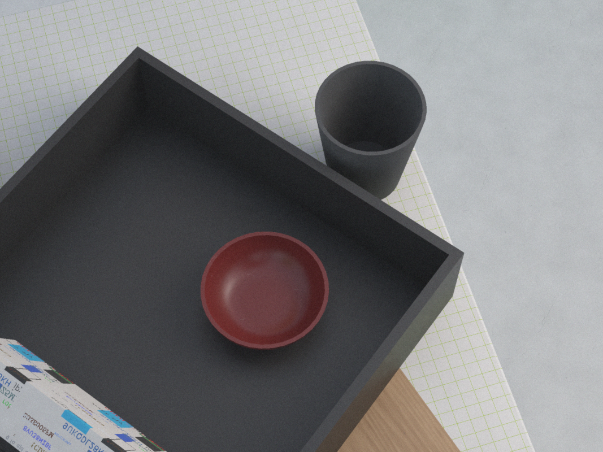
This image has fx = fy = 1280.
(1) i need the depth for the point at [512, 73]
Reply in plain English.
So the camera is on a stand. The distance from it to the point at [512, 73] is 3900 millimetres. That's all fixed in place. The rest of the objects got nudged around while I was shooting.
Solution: 3900 millimetres from the camera.
